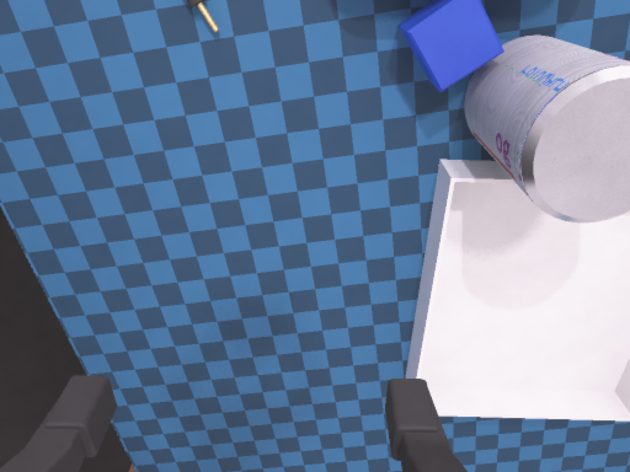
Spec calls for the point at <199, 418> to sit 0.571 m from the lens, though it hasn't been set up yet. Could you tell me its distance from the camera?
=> about 0.463 m
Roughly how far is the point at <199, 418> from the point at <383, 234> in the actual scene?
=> about 0.258 m
